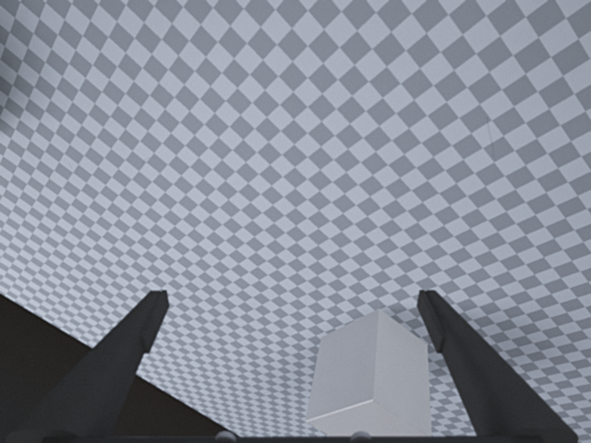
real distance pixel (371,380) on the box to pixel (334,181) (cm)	15.2
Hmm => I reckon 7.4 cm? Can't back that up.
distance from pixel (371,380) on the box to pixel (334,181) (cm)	15.2
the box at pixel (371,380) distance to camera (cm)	29.3
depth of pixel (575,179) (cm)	23.2
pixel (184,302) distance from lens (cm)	40.2
